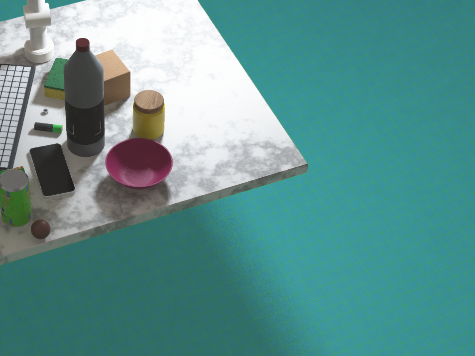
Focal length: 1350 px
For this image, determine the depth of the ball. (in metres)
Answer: 2.9
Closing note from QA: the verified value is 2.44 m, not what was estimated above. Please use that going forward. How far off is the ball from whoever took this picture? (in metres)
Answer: 2.44
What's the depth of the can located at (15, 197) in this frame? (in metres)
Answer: 2.42
